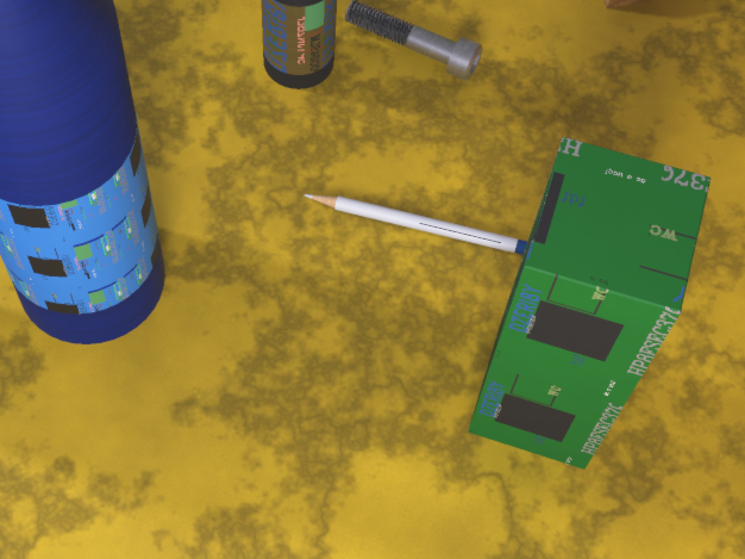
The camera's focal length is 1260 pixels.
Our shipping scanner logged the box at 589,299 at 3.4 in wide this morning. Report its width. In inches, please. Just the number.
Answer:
3.4
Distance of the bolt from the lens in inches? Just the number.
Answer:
40.9
